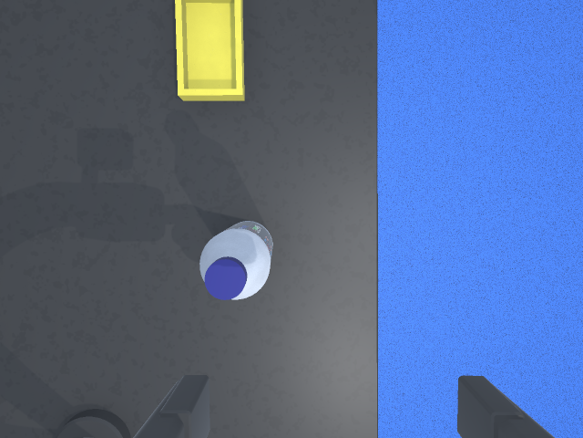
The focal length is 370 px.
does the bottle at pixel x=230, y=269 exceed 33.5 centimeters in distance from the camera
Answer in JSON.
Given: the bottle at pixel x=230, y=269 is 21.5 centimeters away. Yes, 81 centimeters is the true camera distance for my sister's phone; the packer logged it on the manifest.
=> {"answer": false}
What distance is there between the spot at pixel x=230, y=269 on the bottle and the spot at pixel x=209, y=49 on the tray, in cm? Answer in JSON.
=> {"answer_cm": 24.3}
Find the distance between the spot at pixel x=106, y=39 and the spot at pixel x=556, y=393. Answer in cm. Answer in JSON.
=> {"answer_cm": 135.4}
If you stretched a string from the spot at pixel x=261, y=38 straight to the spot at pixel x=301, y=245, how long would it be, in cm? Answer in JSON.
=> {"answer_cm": 20.5}
